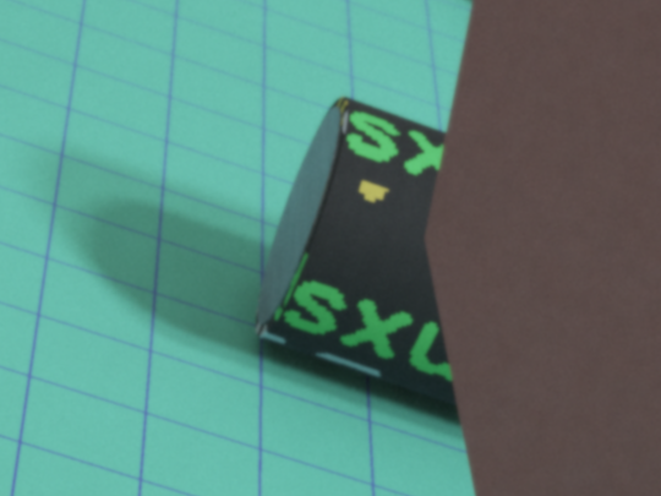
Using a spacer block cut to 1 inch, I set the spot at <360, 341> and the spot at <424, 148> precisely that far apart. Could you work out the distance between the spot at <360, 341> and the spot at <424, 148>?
It comes to 1 inch.
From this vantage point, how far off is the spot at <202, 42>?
That's 17.7 inches.
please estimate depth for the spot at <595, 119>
That's 6.7 inches.
